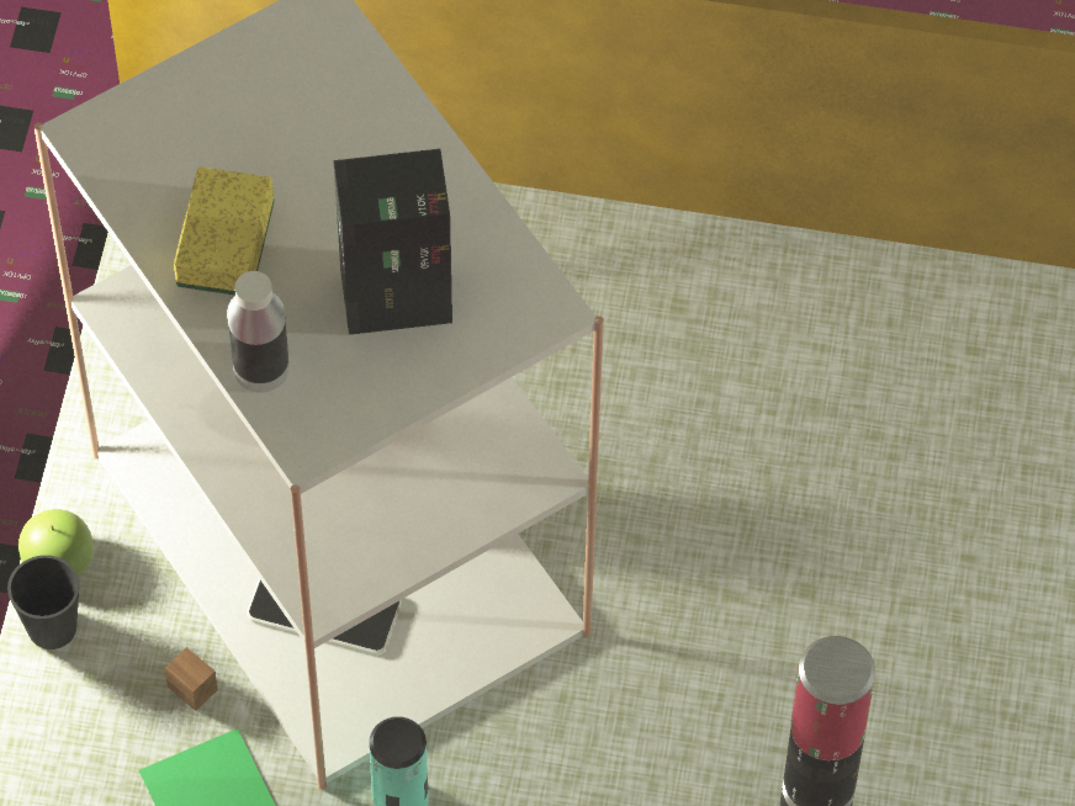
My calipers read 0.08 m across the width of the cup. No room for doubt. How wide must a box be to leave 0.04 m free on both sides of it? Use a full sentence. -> It works out to 0.16 m.
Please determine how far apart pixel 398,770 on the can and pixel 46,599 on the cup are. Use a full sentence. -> From pixel 398,770 on the can to pixel 46,599 on the cup it is 0.52 m.
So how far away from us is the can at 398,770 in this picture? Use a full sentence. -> Along the camera's viewing axis, the can at 398,770 is 4.57 m out.
